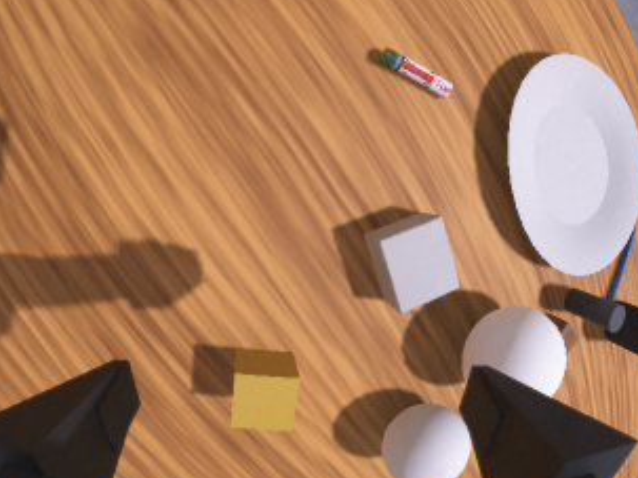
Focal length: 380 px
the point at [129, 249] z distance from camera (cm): 18.9
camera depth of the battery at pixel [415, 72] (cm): 19.5
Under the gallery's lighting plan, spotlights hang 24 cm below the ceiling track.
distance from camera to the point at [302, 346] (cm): 21.4
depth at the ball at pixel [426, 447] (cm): 18.5
